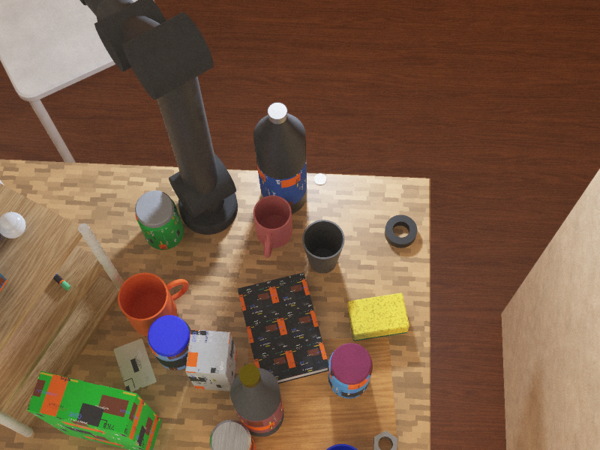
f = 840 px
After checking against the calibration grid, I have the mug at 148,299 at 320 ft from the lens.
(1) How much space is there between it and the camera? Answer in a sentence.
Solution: It looks closer to 5.1 ft, so I'd double-check that 320 ft.
